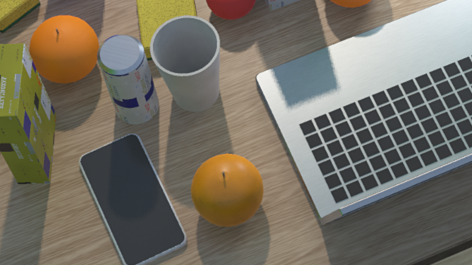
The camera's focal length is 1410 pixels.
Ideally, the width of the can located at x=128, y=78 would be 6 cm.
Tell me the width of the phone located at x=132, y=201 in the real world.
approximately 8 cm
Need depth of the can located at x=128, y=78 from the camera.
approximately 159 cm
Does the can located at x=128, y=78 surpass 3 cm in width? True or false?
true
